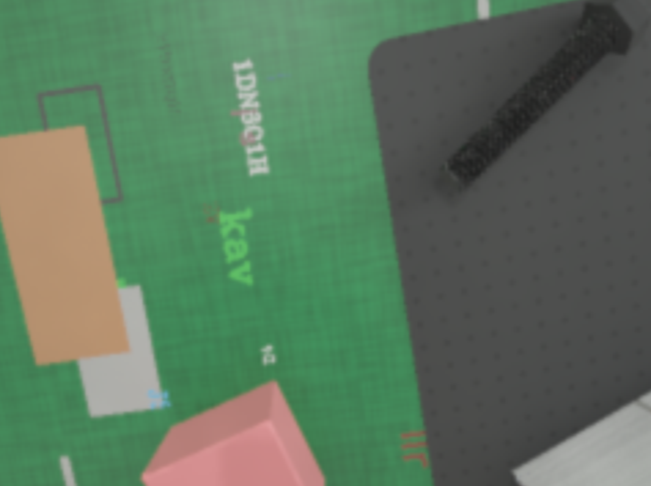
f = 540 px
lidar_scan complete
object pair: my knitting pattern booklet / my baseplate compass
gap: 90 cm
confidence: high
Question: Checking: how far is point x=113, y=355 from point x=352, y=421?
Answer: 9.4 cm

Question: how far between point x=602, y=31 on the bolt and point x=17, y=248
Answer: 20.7 cm

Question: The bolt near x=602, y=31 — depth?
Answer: 18.7 cm

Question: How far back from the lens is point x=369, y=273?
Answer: 20 cm

